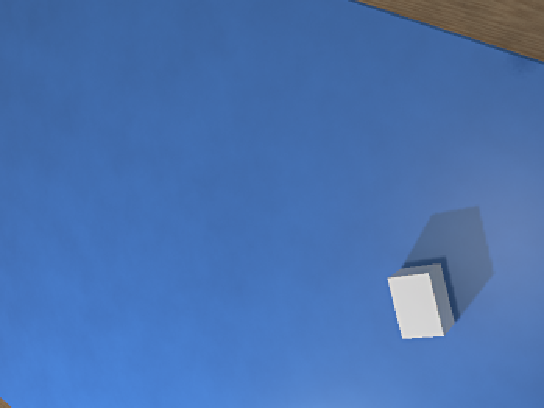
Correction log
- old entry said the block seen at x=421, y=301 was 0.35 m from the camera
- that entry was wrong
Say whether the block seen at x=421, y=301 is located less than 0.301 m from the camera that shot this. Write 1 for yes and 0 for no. 0
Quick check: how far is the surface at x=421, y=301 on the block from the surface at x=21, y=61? 0.522 m.
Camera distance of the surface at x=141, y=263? 0.609 m.
